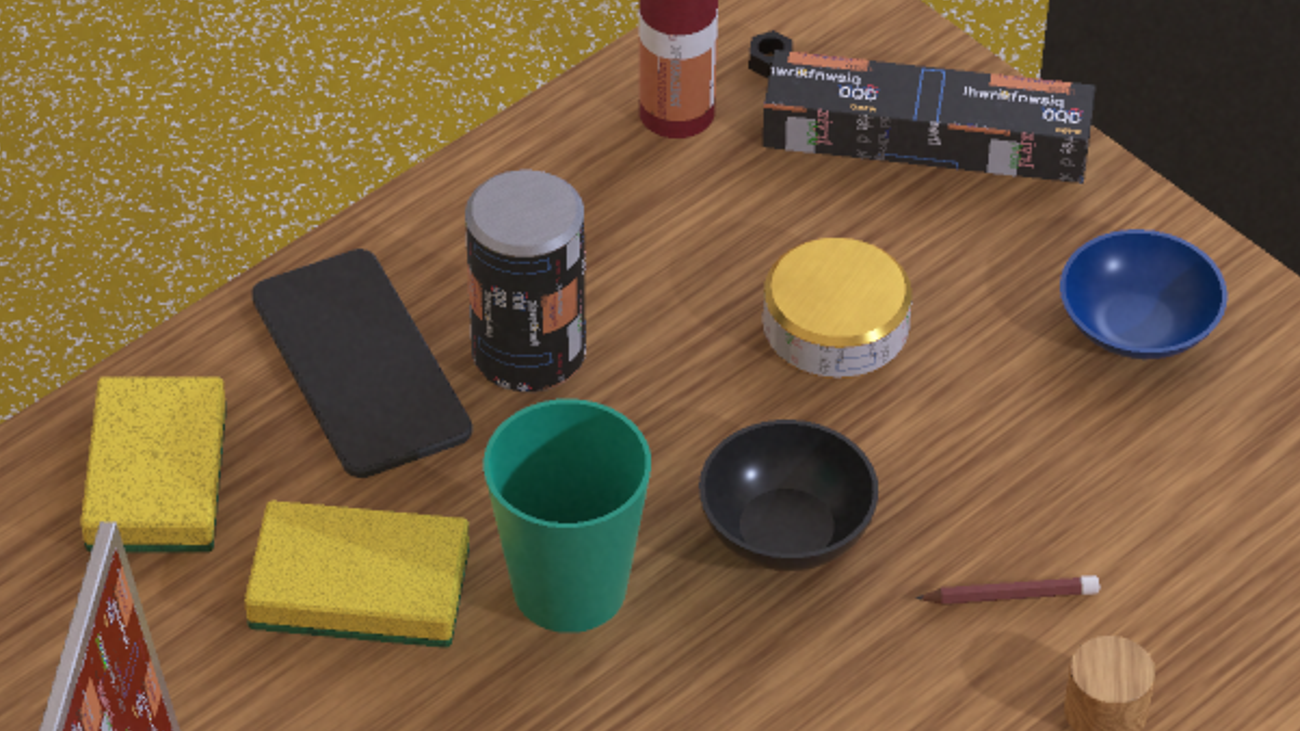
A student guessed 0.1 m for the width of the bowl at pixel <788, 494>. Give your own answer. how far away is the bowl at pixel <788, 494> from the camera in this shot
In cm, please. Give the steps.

True span ≈ 9.8 cm
Edges: (699, 495), (877, 495)
Span in pixels = 877 - 699 = 178 px
Focal length ≈ 3830 px
Distance from the camera = focal length · true span / span in pixels = 3830 · 9.8 / 178 = 210.9 cm
